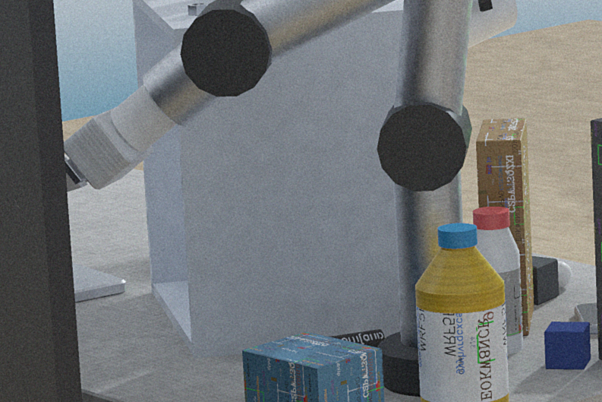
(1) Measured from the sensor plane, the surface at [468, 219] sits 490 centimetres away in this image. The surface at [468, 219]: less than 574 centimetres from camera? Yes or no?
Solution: yes
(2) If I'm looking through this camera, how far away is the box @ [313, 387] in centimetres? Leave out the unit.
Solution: 176
